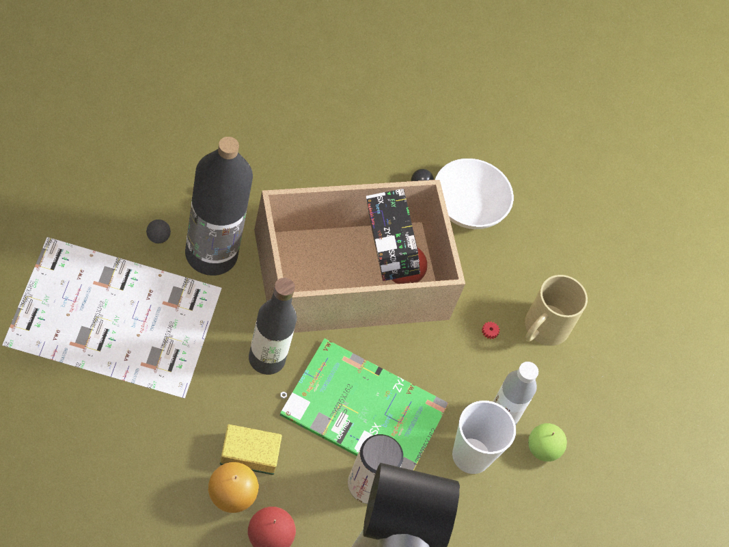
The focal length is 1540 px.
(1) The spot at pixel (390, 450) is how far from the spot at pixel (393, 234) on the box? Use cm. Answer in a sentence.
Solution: It comes to 37 centimeters.
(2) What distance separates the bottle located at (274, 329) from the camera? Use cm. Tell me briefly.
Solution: Somewhere near 233 centimeters.
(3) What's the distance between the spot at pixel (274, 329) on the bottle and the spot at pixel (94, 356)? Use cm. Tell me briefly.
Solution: About 30 centimeters.
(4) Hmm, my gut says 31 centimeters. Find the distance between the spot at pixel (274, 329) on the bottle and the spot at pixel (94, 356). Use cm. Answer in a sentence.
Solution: That's roughly 30 centimeters.
